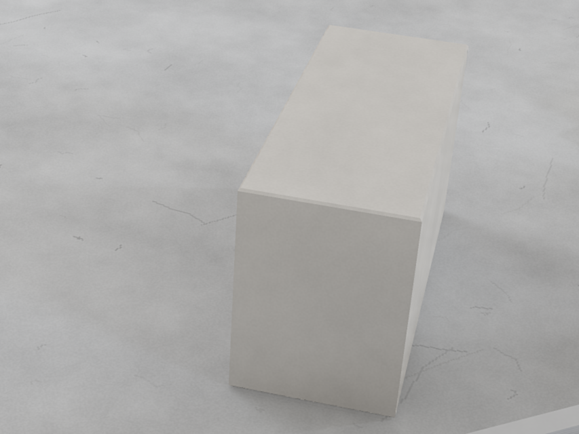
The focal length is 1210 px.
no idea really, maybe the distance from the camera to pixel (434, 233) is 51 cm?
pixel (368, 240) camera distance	37.1 cm
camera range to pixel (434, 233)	46.2 cm
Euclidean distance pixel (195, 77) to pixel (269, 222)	26.4 cm
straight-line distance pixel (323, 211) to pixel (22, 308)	13.5 cm
